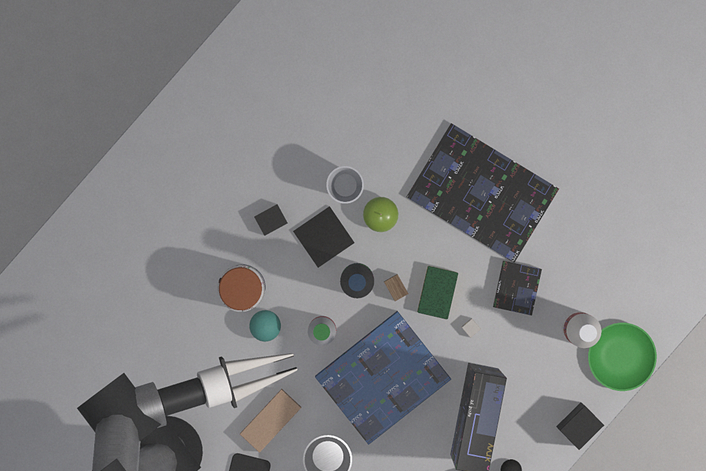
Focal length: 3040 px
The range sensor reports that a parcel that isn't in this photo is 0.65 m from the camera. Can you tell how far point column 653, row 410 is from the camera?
The camera is 6.09 m from point column 653, row 410.

